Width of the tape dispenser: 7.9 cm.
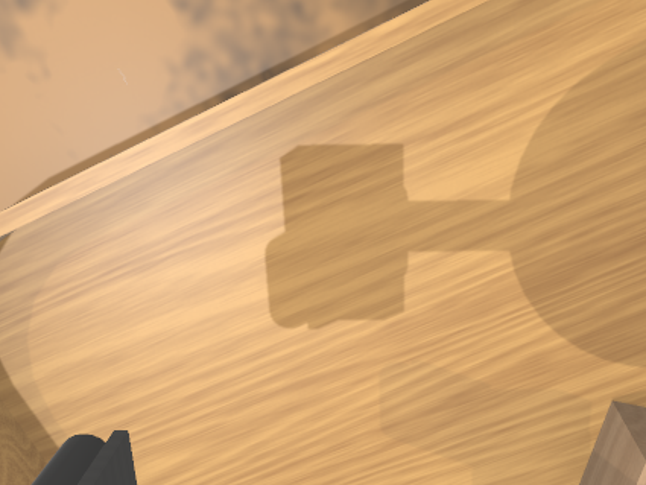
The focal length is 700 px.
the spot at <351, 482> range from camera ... 17.5 cm
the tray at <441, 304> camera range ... 15.8 cm
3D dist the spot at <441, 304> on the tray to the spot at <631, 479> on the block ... 5.5 cm
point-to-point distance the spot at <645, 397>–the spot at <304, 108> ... 10.3 cm
